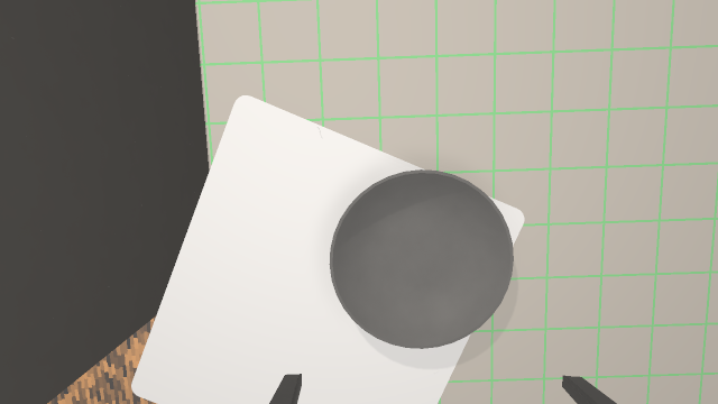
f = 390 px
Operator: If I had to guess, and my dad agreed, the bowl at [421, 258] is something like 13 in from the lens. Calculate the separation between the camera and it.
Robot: 16 in.
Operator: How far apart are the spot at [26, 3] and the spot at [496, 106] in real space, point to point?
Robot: 25 in.
